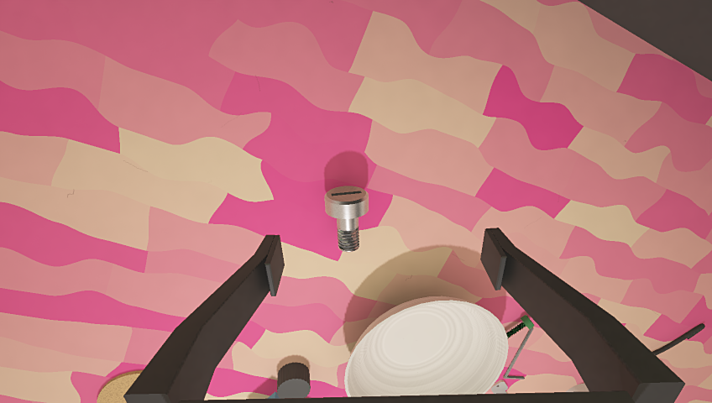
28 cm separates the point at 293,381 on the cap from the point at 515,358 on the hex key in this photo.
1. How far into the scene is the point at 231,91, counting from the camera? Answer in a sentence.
It's 28.2 cm away.
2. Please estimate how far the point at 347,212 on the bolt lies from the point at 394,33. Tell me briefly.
14.7 cm
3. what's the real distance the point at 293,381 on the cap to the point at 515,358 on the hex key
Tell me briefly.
28 cm
